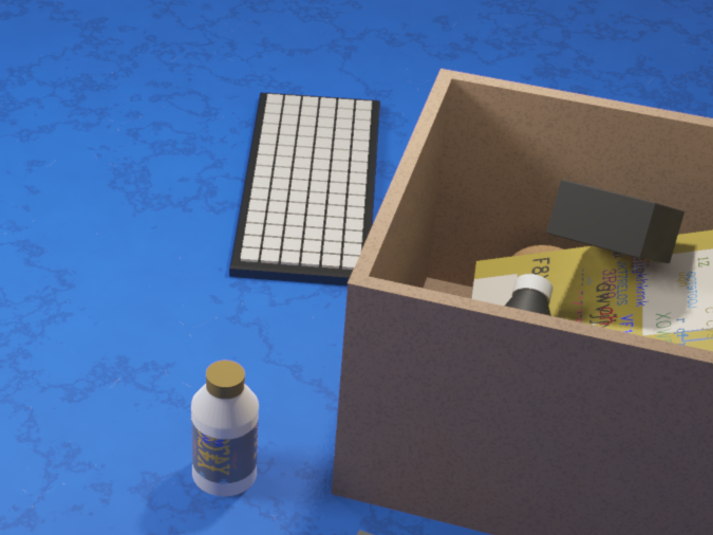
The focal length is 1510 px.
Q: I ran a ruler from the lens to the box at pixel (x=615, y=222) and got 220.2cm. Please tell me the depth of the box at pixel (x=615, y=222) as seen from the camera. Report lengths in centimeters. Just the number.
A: 220.2
